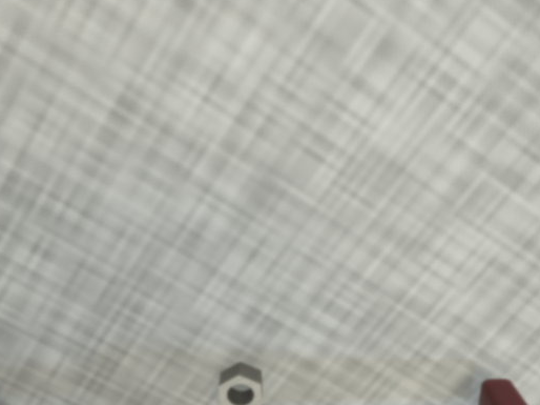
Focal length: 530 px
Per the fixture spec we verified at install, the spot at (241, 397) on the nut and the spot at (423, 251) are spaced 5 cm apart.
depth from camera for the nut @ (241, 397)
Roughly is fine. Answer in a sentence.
The depth of the nut @ (241, 397) is 12 cm.

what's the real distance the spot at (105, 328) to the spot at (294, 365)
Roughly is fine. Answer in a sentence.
The distance from the spot at (105, 328) to the spot at (294, 365) is 4 cm.

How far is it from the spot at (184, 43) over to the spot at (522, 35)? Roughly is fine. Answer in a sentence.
Between the spot at (184, 43) and the spot at (522, 35), the distance is 6 cm.

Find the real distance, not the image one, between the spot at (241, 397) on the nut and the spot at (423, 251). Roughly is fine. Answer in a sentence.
Between the spot at (241, 397) on the nut and the spot at (423, 251), the distance is 5 cm.

